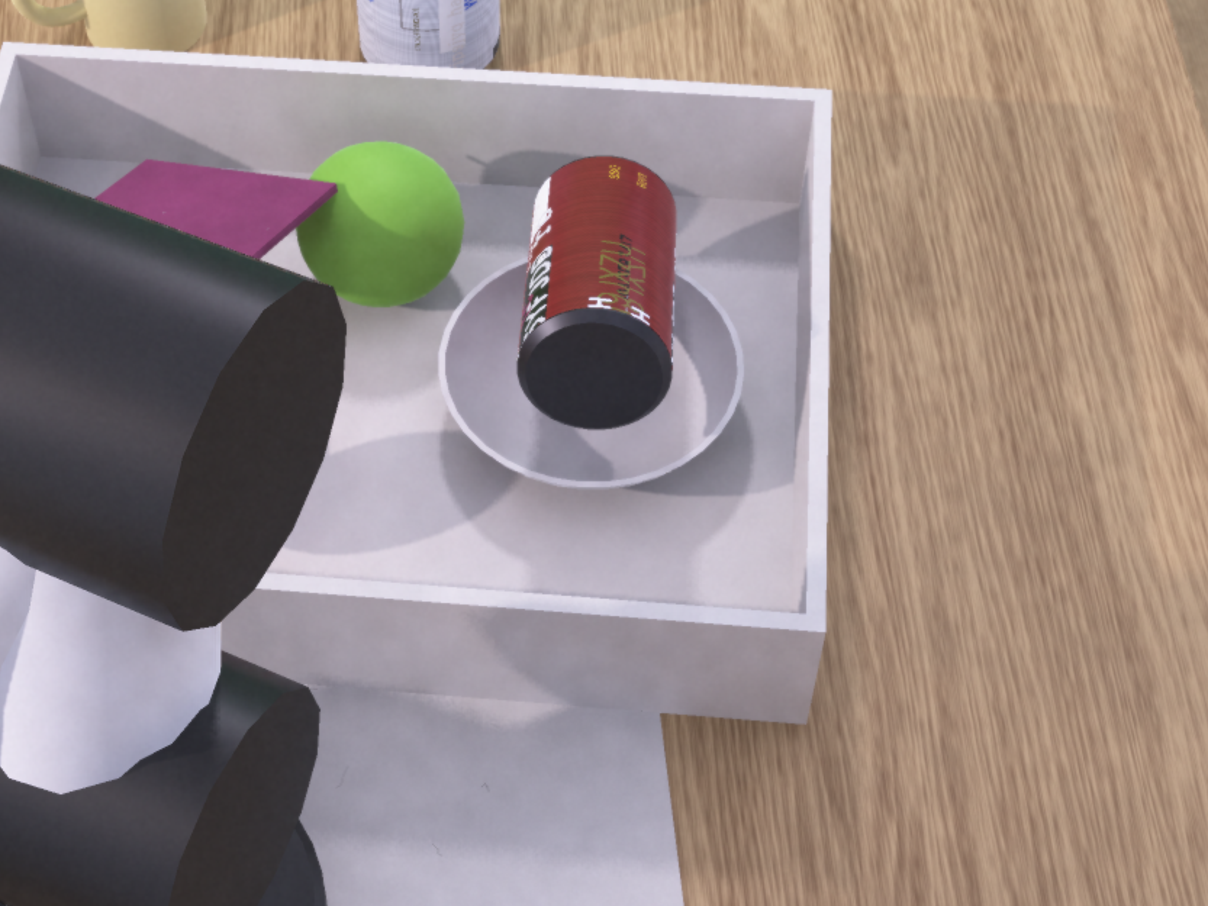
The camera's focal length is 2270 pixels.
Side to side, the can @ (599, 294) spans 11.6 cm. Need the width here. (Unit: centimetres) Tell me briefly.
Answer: 11.6 cm wide.
